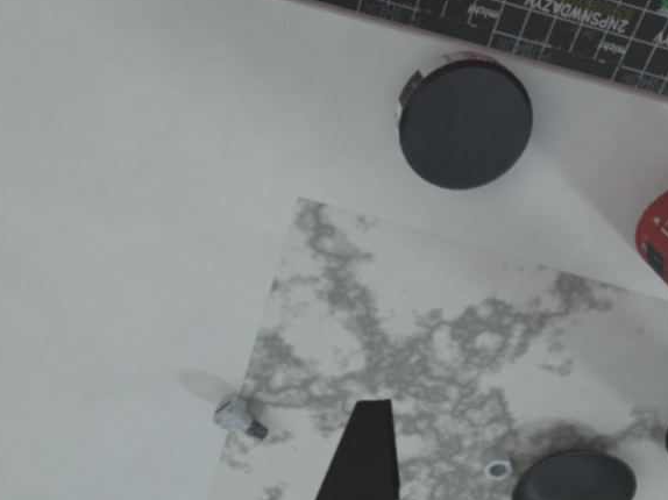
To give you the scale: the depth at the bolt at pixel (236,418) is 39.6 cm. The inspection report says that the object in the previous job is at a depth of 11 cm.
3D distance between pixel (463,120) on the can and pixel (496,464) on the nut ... 27.5 cm
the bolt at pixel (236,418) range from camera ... 39.6 cm
